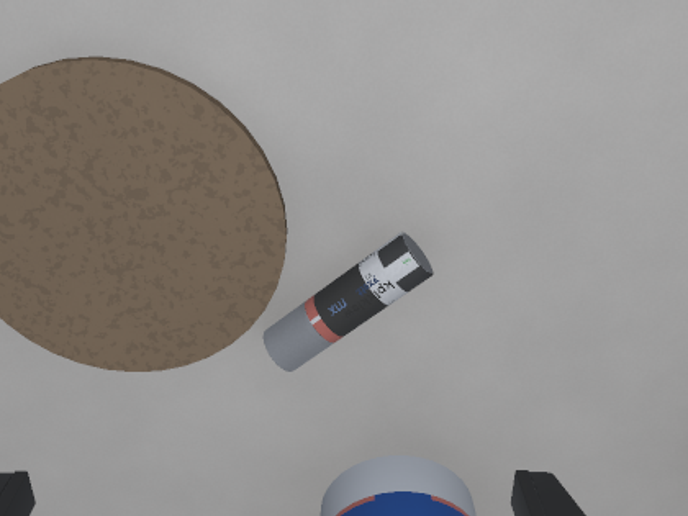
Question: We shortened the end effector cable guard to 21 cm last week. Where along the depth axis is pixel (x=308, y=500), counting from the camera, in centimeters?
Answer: 22.8 cm.

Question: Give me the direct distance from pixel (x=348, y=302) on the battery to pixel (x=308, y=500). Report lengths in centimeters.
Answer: 9 cm.

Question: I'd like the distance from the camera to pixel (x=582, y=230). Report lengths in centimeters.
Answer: 18 cm.

